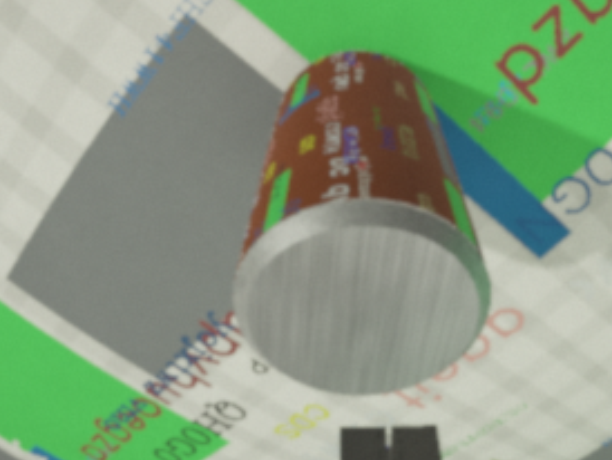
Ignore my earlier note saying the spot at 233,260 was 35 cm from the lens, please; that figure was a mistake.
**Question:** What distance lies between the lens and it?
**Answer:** Around 29 cm.

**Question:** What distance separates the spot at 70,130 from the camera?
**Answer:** Around 26 cm.

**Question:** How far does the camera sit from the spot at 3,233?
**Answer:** Around 29 cm.

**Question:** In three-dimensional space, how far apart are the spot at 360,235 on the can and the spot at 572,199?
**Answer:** Around 17 cm.

